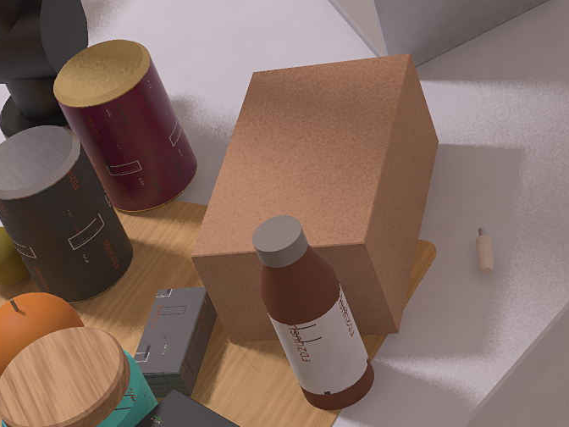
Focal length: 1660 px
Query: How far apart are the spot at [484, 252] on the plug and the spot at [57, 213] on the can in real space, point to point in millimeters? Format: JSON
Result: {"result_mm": 287}
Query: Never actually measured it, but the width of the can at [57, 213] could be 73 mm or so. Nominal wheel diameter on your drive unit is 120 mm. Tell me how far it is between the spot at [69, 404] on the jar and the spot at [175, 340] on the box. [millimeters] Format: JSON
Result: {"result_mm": 135}
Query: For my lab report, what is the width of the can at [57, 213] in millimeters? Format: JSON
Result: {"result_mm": 72}
